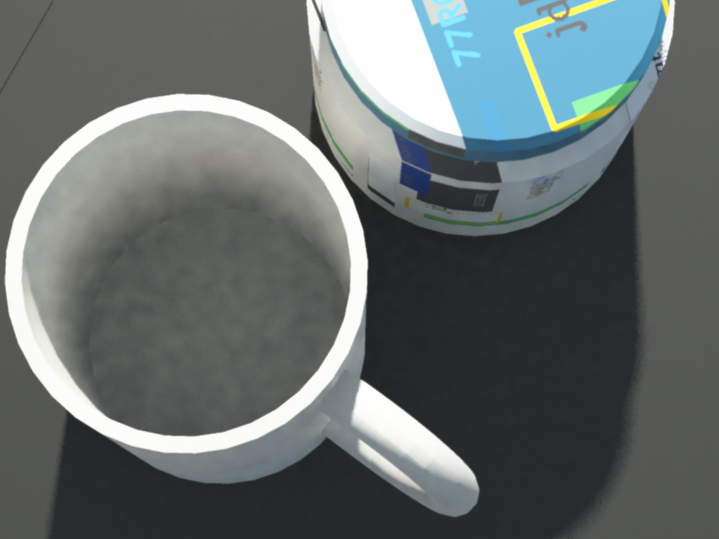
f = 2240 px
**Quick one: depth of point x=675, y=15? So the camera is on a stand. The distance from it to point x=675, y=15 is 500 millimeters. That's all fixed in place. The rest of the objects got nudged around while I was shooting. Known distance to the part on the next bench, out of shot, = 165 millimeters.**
500 millimeters

